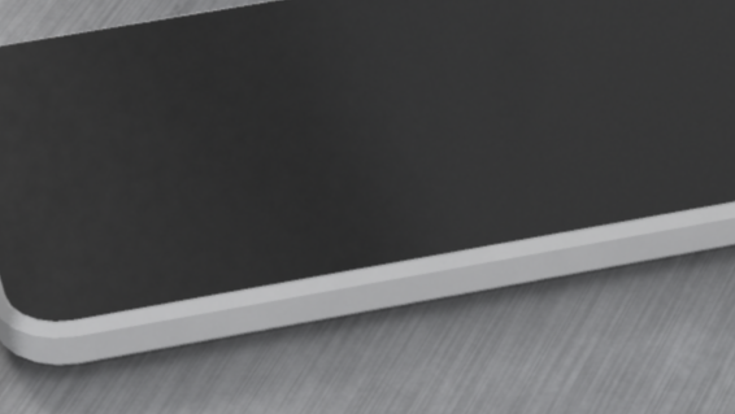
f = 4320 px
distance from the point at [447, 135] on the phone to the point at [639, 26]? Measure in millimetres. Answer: 43 mm or so.
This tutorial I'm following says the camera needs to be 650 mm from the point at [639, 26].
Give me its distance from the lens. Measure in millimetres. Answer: Roughly 701 mm.
